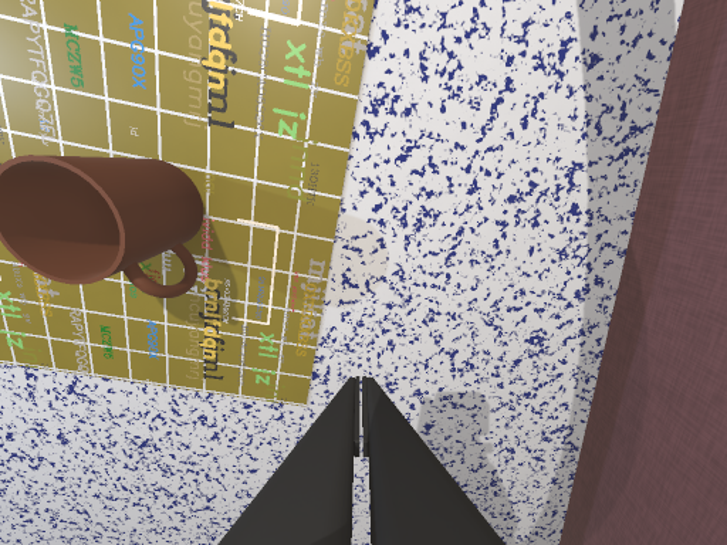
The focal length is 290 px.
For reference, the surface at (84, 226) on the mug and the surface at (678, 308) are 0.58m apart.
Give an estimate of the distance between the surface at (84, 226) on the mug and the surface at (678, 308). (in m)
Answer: 0.58m
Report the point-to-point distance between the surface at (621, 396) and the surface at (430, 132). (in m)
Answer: ~0.448m
